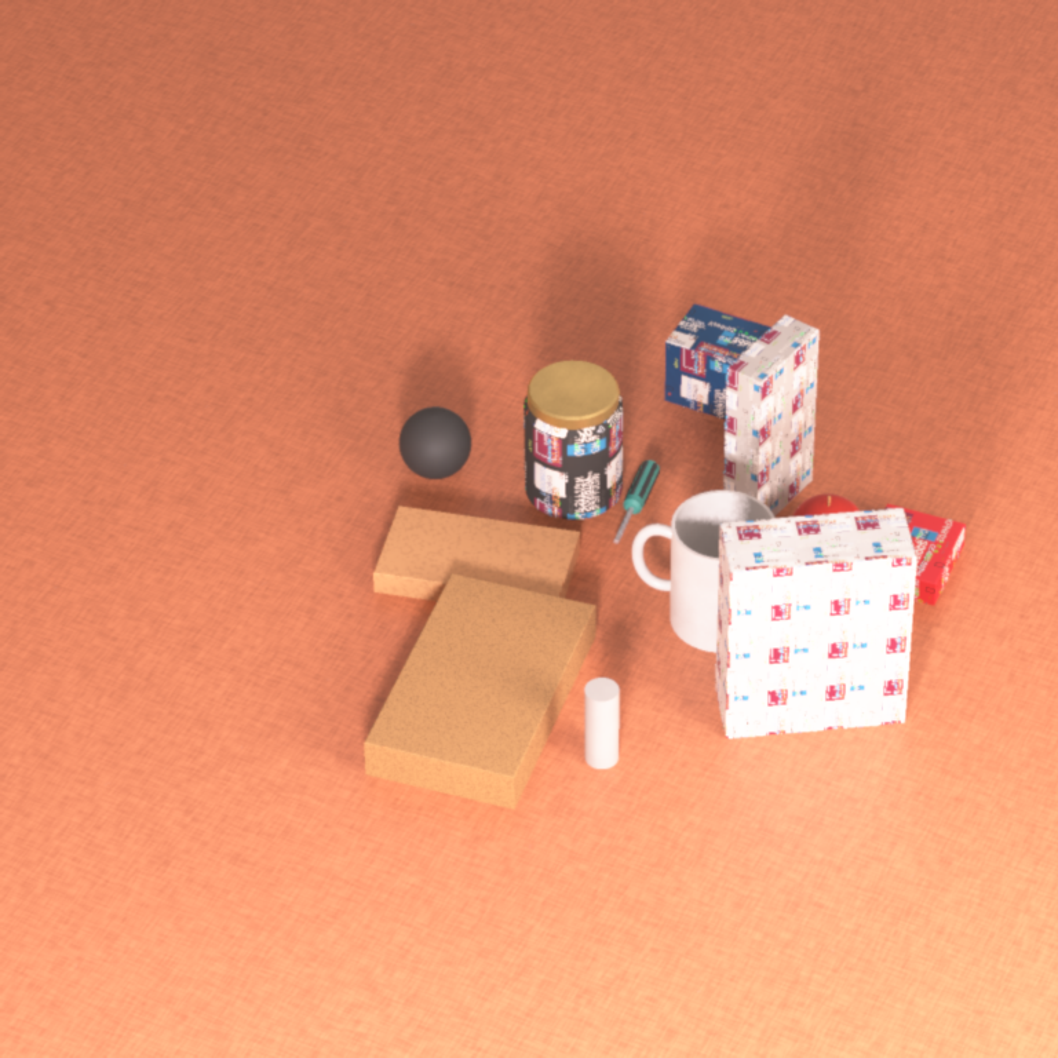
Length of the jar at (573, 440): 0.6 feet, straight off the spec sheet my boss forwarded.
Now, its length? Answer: 0.6 feet.
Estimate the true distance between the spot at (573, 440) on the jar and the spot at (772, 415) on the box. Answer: 0.8 feet.
